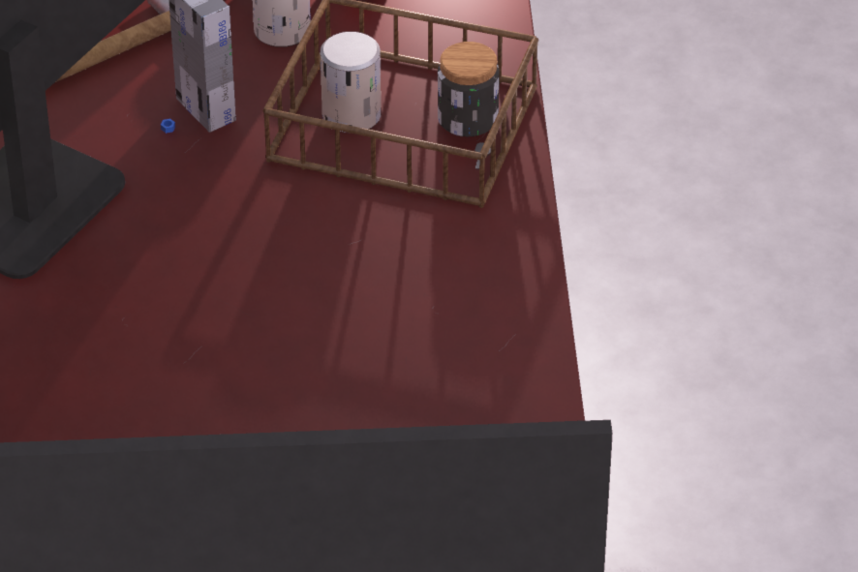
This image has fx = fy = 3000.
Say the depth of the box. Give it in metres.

3.68

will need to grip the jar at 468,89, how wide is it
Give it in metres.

0.07

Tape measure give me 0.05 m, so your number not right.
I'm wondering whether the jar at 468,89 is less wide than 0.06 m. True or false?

True.

